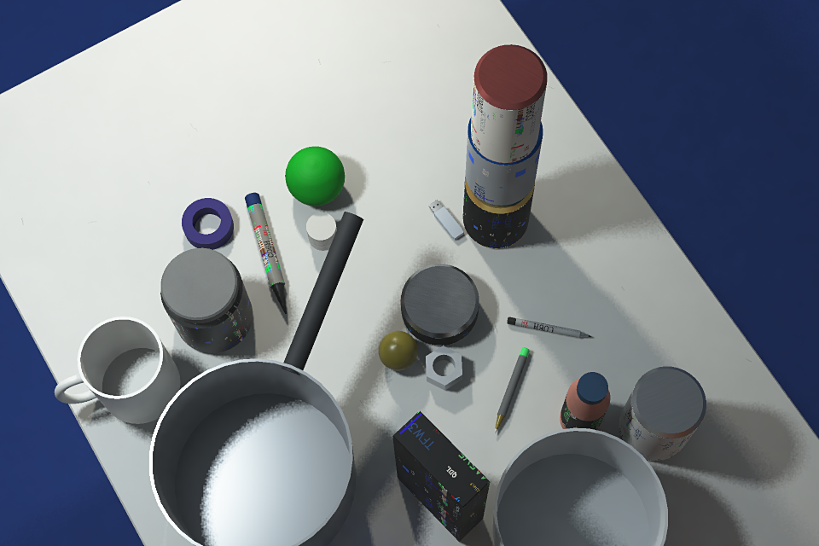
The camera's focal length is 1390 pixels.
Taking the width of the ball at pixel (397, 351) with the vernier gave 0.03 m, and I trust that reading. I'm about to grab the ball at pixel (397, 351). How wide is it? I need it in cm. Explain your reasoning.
True size = 3.0 cm (from the question)
Answer: 3.0 cm
